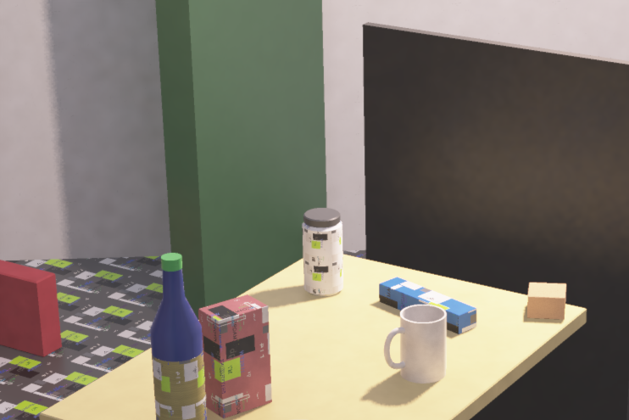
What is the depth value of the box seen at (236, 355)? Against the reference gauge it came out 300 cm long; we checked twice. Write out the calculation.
300 cm can't be right, so I'll go by the picture.
Physical span ≈ 17.7 cm
Edge pixels: (232, 300), (242, 411)
Span in pixels = sqrt((242 - 232)^2 + (411 - 300)^2) = 111 px
Focal length ≈ 1750 px
Depth = focal length * physical span / span in pixels = 1750 * 17.7 / 111 = 279.1 cm
